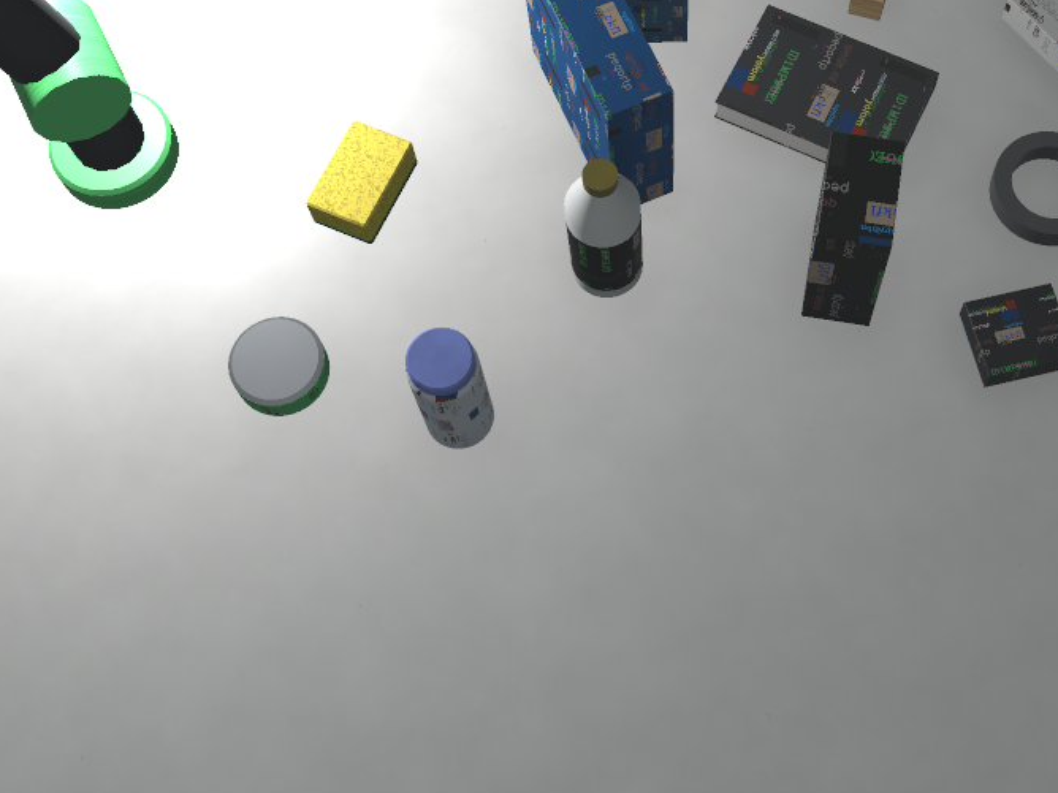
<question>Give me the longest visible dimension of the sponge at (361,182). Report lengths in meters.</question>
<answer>About 0.1 meters.</answer>
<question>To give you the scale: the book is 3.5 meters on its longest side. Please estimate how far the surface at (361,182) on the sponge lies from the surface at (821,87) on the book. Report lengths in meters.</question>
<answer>About 0.44 meters.</answer>
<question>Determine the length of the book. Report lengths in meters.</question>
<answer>It looks closer to 0.18 meters, so I'd double-check that 3.5 meters.</answer>
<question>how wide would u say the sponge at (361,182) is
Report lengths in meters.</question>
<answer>About 0.07 meters.</answer>
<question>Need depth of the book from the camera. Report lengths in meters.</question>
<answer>About 1.54 meters.</answer>
